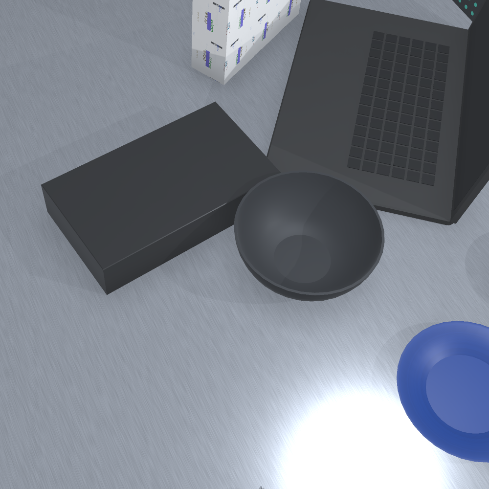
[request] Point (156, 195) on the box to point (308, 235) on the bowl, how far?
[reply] 18.8 centimetres
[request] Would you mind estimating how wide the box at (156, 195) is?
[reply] 14.6 centimetres
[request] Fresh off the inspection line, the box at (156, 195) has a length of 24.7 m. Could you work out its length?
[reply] About 24.7 centimetres, going by the photo. Is 24.7 m a typo?
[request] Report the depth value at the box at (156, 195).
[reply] 88.7 centimetres
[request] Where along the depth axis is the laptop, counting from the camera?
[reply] 104.5 centimetres
